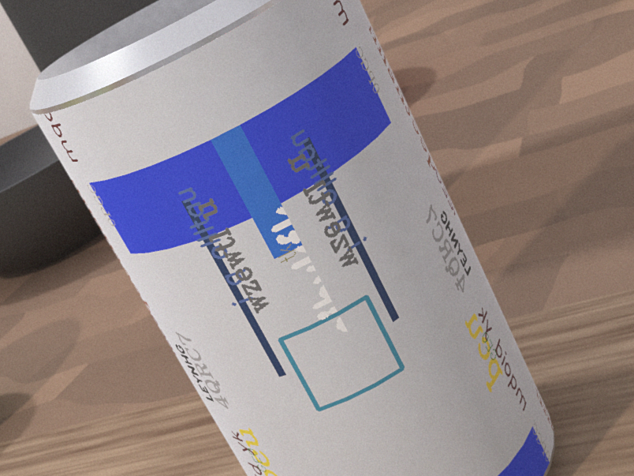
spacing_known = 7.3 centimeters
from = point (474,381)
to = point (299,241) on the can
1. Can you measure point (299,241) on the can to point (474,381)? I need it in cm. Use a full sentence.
The 3D distance between point (299,241) on the can and point (474,381) comes to 7.3 cm.
